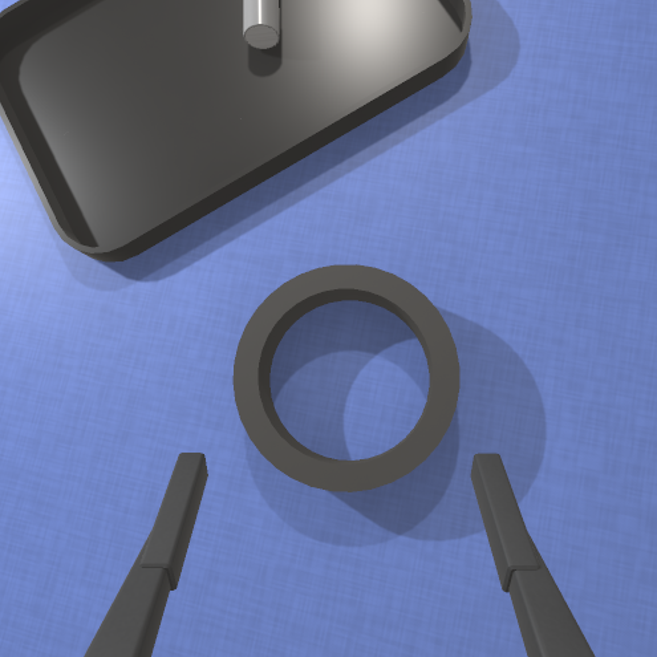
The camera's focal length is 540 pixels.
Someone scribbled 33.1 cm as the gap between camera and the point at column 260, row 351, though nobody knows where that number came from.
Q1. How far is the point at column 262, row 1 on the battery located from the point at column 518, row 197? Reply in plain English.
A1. Around 16.1 cm.

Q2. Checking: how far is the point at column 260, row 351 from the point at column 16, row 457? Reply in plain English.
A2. That's roughly 13.9 cm.

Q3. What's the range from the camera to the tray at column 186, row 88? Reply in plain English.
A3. Depth: 29 cm.

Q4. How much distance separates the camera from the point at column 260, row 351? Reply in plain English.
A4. Looks like 24 cm.

